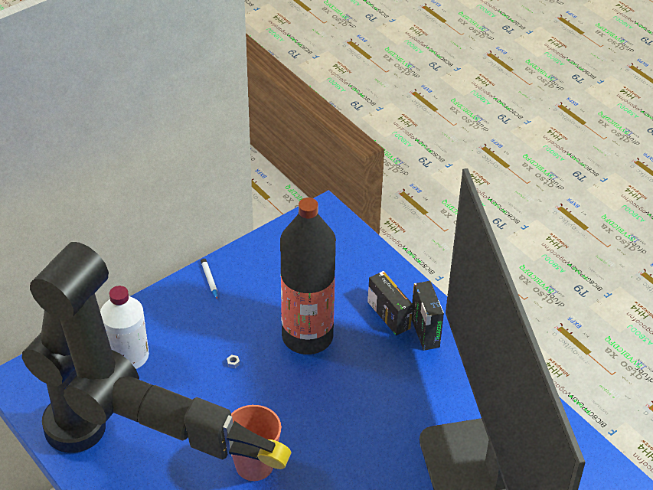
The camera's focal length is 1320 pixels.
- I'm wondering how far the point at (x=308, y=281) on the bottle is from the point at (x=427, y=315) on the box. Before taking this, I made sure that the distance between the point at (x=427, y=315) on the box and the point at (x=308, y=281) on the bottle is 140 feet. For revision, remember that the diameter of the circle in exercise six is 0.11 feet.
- That 140 feet doesn't fit this picture. I'd estimate 0.7 feet.
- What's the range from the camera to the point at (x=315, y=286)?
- 6.9 feet
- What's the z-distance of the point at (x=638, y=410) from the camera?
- 10.4 feet
